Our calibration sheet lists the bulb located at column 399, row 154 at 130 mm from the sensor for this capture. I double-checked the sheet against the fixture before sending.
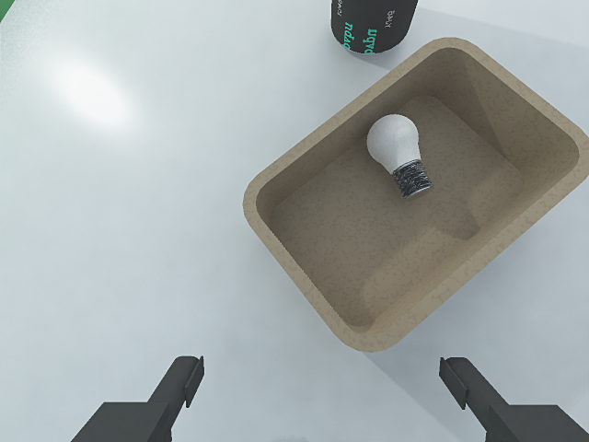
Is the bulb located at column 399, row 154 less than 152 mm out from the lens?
Yes.
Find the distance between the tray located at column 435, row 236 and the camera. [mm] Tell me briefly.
It's 139 mm away.
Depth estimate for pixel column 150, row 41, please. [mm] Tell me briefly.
It's 184 mm away.
